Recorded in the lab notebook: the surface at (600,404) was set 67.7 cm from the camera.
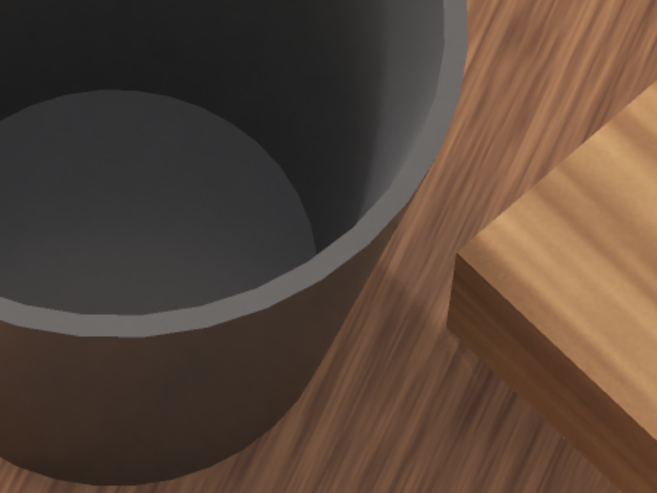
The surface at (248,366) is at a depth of 64.3 cm.
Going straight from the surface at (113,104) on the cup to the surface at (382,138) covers 5.9 cm.
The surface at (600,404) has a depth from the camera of 67.7 cm.
